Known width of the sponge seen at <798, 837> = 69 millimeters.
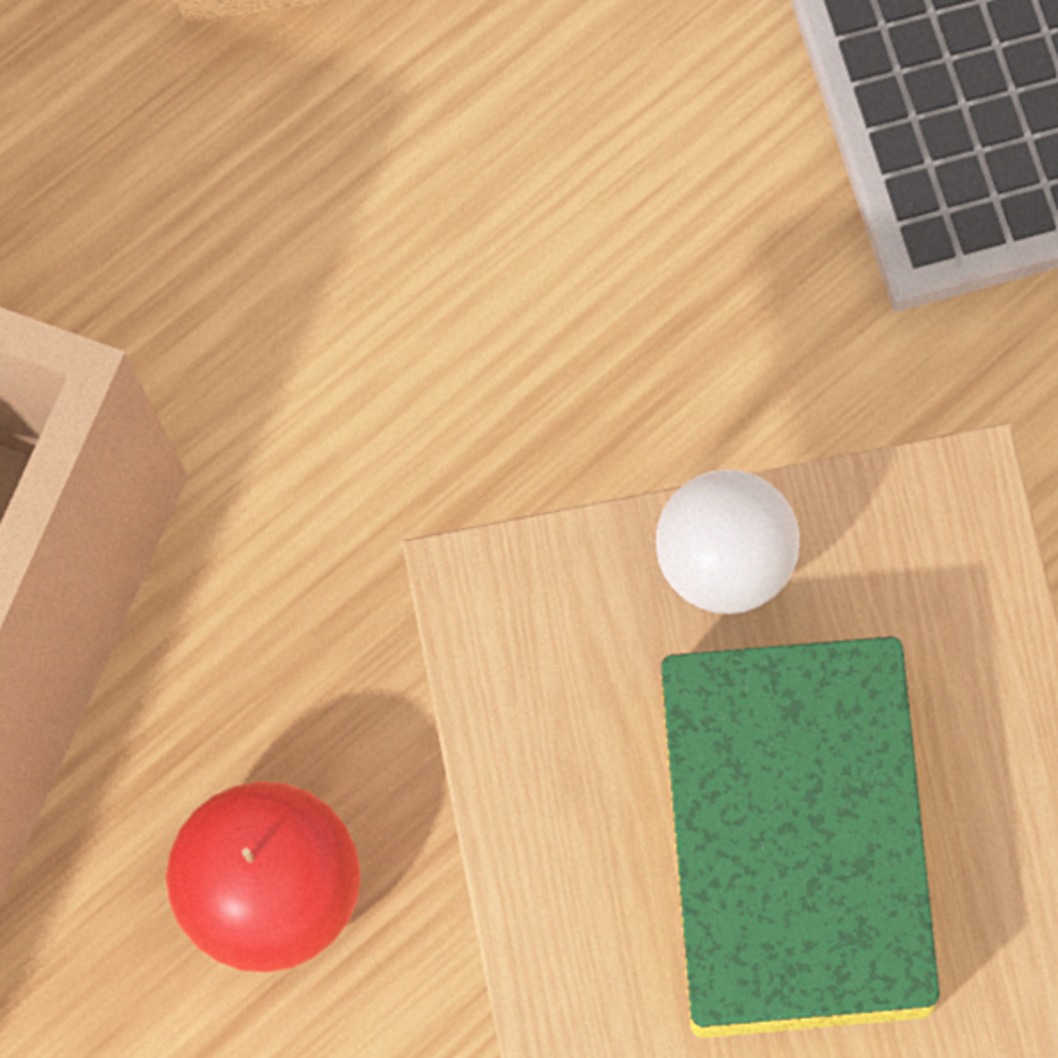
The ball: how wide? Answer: About 40 millimeters.
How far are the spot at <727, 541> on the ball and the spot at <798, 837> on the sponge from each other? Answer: About 86 millimeters.
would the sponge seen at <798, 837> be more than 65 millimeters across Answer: Yep.
